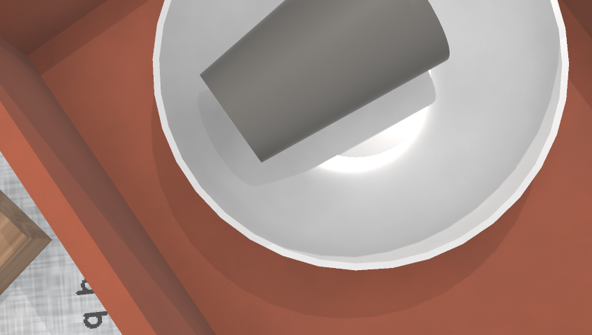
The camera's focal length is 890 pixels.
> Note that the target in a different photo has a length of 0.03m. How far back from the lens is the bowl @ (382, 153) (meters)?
0.443m
